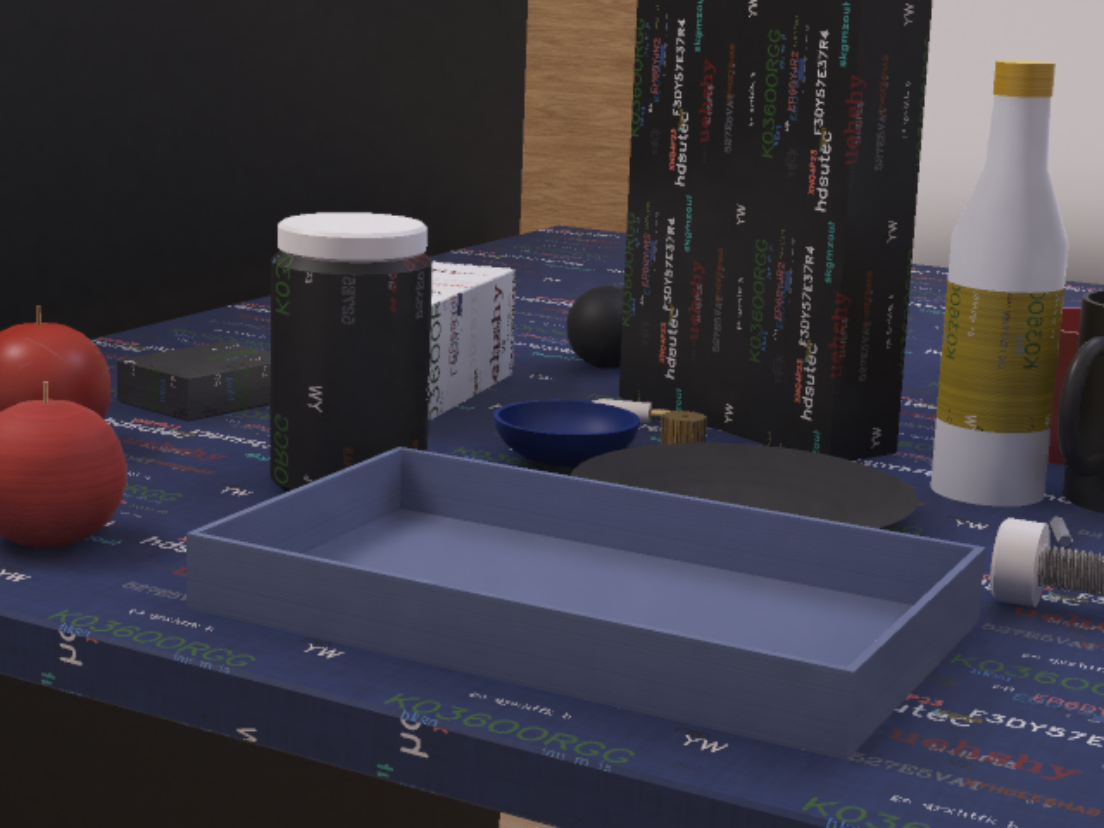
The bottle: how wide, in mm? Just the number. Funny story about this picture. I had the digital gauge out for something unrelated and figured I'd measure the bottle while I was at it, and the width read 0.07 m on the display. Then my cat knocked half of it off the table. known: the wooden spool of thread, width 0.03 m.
70
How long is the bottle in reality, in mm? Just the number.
282
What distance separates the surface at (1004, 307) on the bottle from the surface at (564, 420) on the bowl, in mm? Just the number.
318
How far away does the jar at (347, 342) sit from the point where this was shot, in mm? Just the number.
1229
